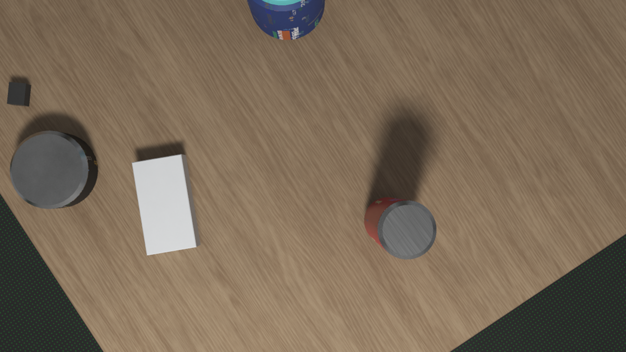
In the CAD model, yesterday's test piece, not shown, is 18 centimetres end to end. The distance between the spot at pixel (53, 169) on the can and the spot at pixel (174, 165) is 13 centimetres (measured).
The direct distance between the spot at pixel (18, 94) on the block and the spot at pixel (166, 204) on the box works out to 21.3 centimetres.
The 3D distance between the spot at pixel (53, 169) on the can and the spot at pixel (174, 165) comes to 13 centimetres.
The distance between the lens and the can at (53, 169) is 58.3 centimetres.
